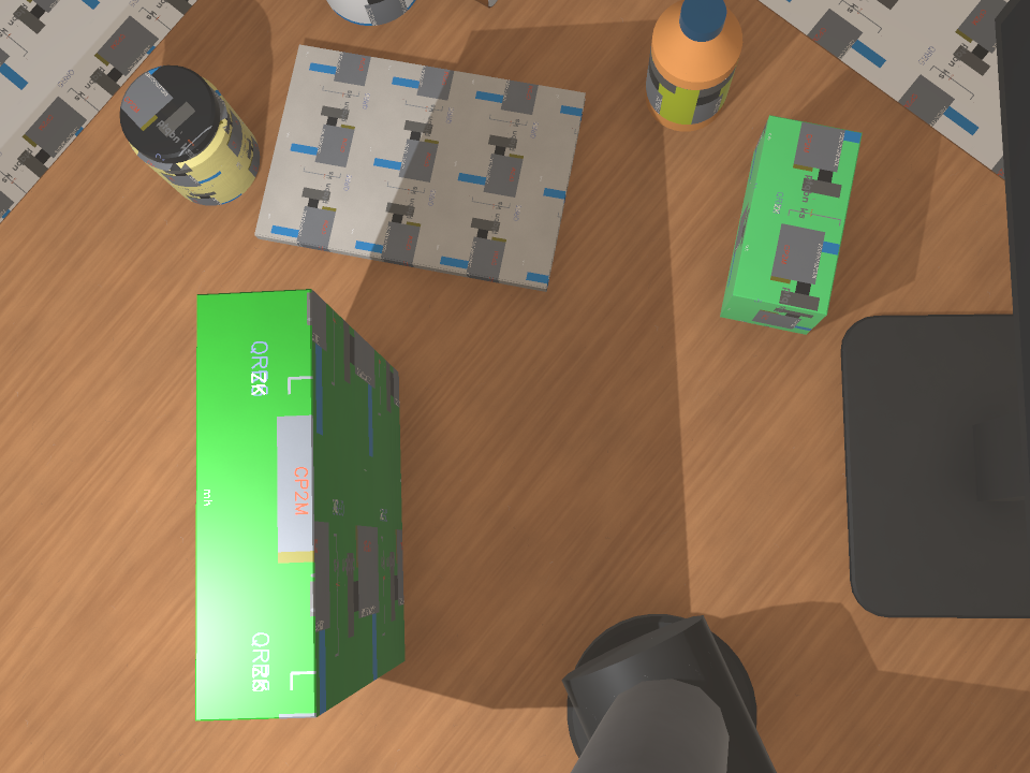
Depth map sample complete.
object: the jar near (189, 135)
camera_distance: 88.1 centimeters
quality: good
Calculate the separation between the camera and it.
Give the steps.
Depth ≈ 88.1 cm (as stated)
No estimate is needed, so the answer is 88.1 cm.
